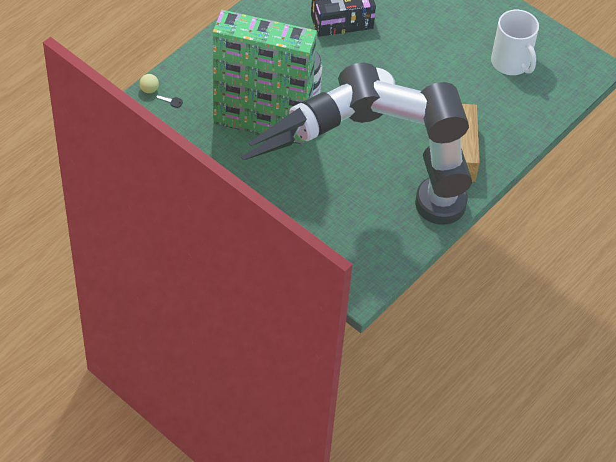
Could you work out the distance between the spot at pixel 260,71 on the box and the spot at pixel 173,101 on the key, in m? 0.27 m
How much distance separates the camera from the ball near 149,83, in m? 3.26 m
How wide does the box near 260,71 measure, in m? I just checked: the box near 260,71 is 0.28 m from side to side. 0.28 m
